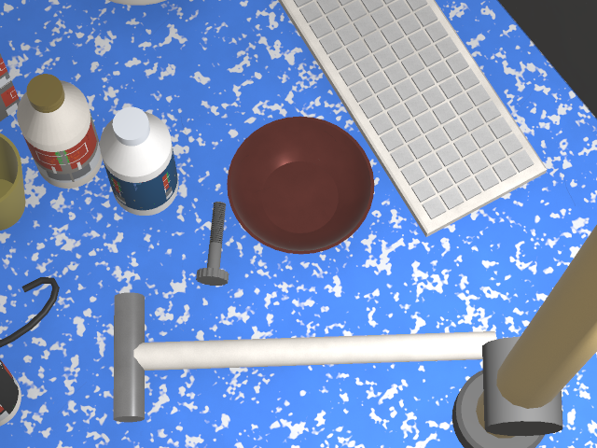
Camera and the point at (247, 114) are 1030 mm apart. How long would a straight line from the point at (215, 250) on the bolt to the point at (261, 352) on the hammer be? about 82 mm
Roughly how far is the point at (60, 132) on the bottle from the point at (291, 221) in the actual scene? about 182 mm
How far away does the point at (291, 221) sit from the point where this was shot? about 999 mm
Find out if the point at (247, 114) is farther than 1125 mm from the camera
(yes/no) no
